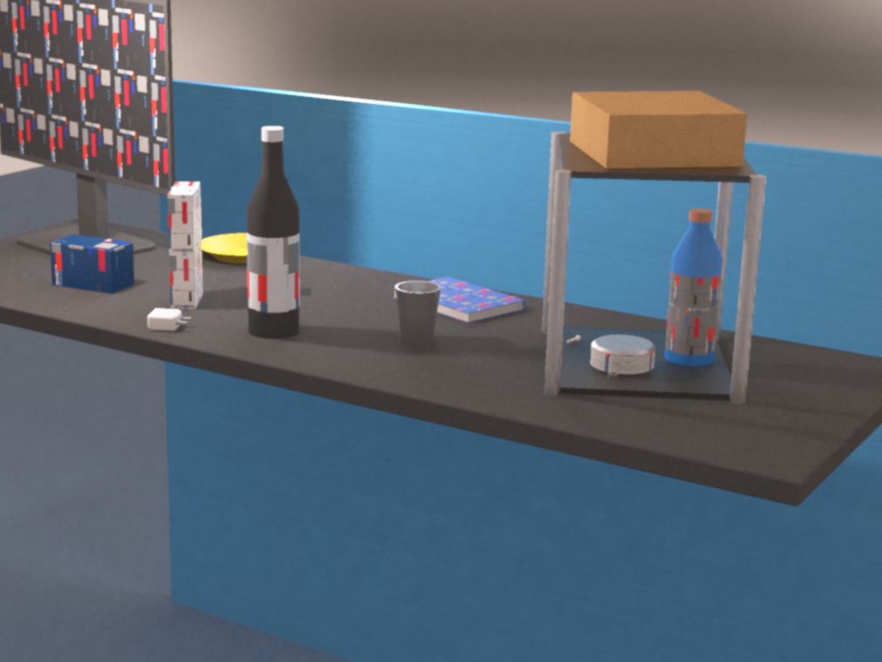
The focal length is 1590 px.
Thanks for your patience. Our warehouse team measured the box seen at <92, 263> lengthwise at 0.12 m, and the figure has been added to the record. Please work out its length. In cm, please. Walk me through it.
True span ≈ 12.0 cm (as stated)
Answer: 12.0 cm
